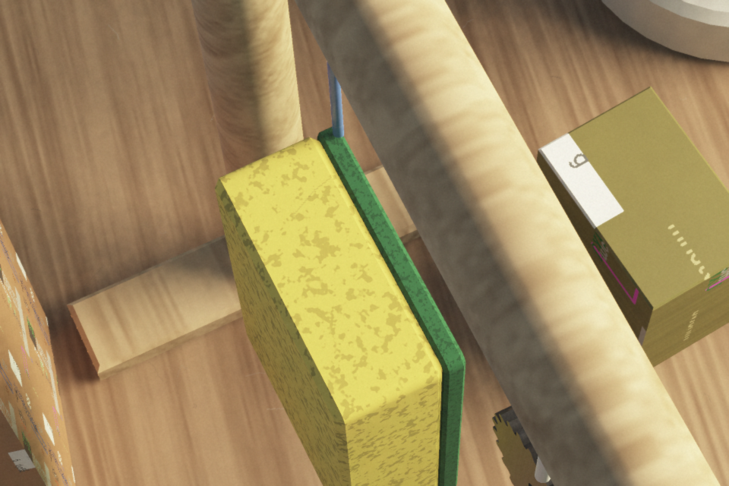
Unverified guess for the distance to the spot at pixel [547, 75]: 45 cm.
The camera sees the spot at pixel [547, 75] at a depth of 79 cm.
